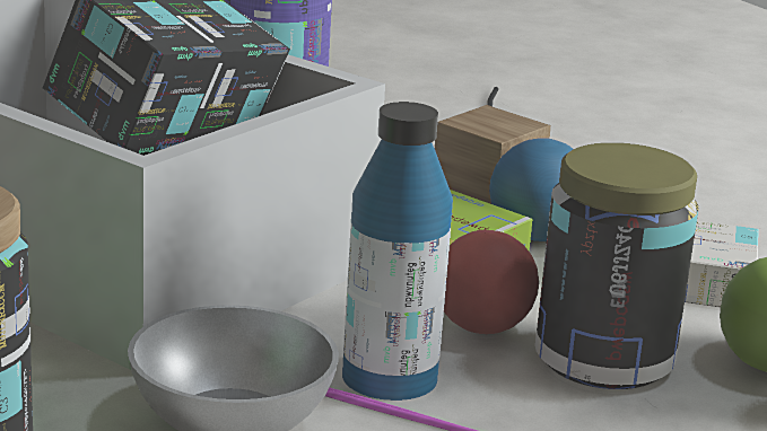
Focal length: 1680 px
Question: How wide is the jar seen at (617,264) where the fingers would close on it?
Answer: 8 cm

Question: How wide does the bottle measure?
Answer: 5 cm

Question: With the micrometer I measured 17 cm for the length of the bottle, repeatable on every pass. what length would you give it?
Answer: 17 cm

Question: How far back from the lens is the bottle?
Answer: 92 cm

